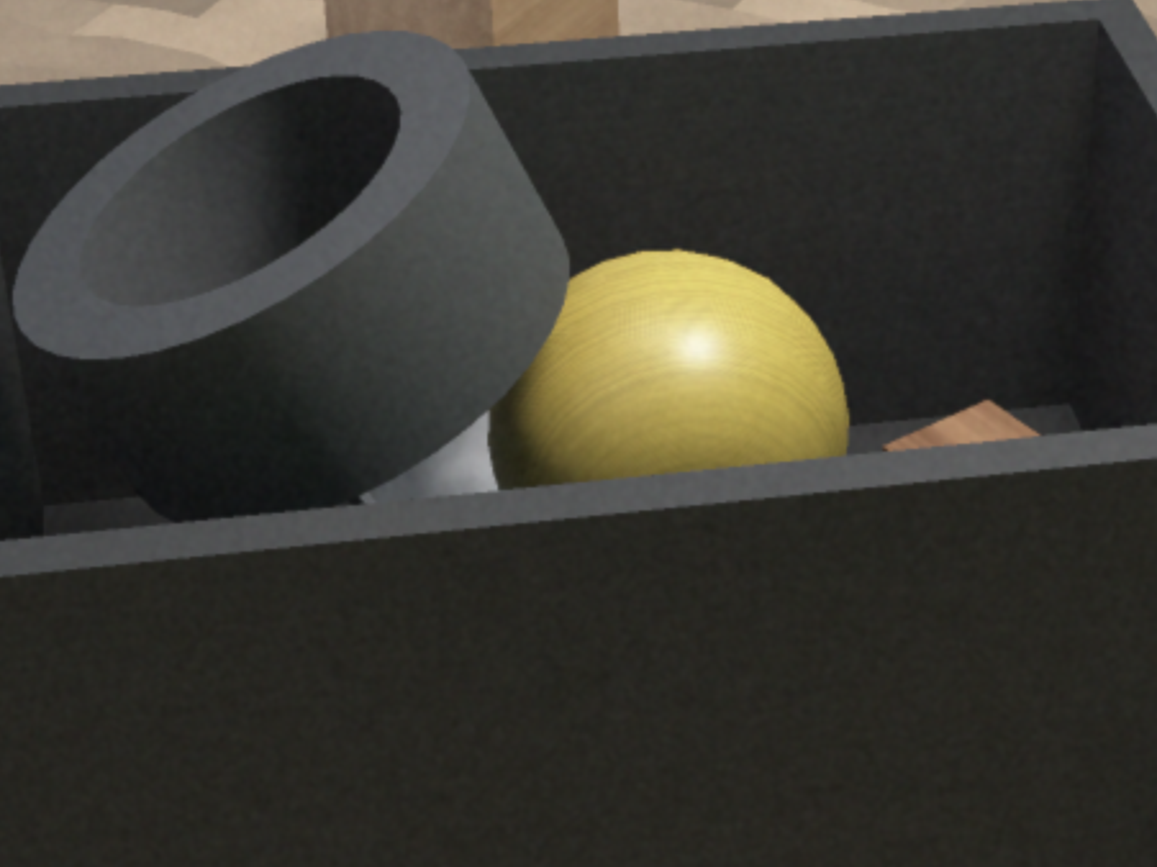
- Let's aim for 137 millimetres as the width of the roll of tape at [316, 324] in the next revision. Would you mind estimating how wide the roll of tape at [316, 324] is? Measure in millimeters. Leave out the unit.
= 103
